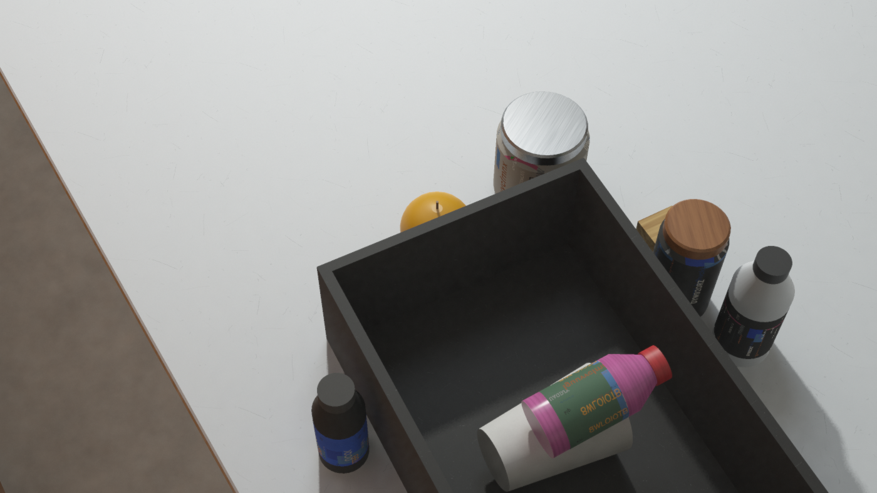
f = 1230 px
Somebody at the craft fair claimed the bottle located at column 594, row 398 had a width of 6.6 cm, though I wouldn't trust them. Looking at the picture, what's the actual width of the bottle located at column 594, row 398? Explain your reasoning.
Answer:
Depth: about 96.4 cm
Edges: (584, 367), (614, 423)
Size in the image = sqrt((614 - 584)^2 + (423 - 367)^2) = 64 px
Actual size = depth * size in the image / focal length = 96.4 * 64 / 1230 = 5.0 cm
